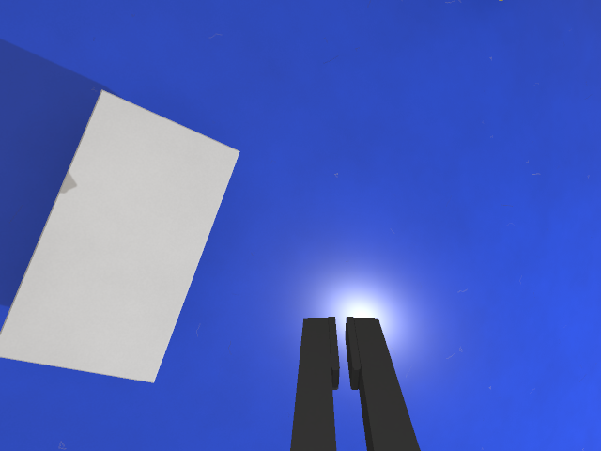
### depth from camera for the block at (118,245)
14.3 cm or so.

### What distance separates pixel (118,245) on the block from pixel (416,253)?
roughly 19.6 cm

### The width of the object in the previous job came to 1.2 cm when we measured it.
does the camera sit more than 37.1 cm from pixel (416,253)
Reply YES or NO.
NO

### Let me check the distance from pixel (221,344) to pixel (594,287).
~35.1 cm

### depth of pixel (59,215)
Approximately 13.6 cm.

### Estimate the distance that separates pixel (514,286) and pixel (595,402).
About 17.3 cm apart.

